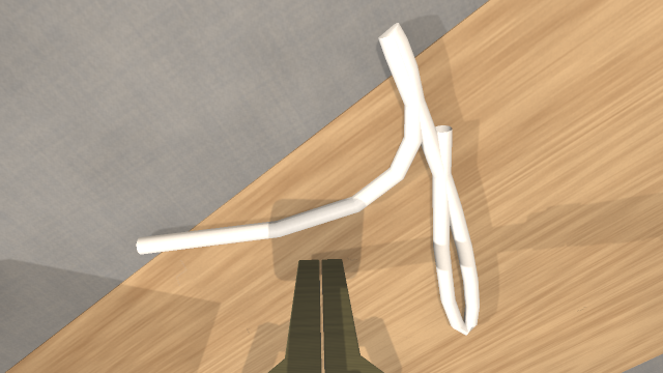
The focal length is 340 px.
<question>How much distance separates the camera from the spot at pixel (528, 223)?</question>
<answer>Around 122 millimetres</answer>
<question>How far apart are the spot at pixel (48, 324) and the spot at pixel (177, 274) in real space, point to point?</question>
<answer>Around 53 millimetres</answer>
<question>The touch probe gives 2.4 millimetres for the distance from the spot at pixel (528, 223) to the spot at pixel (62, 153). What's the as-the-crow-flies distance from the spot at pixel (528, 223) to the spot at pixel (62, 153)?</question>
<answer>That 2.4 millimetres doesn't fit this picture. I'd estimate 148 millimetres.</answer>
